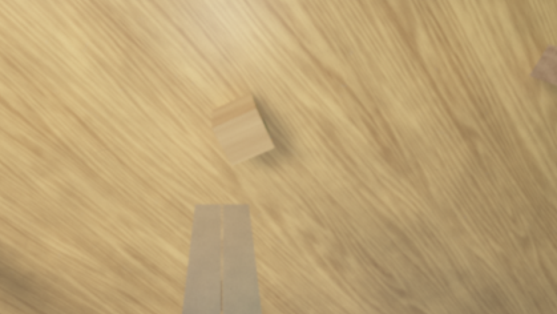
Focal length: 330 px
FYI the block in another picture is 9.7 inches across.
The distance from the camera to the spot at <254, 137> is 10 inches.
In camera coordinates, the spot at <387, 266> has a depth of 15.9 inches.
